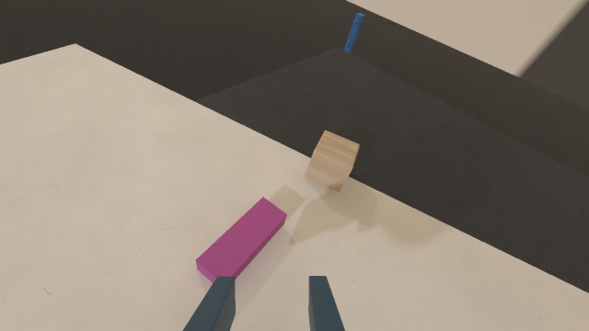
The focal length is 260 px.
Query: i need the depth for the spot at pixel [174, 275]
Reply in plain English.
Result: Depth: 17.3 cm.
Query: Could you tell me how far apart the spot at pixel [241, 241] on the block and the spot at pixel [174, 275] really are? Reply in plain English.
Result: Roughly 4.8 cm.
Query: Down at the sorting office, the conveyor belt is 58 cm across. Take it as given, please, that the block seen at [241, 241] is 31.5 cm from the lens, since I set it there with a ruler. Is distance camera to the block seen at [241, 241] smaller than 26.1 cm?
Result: No
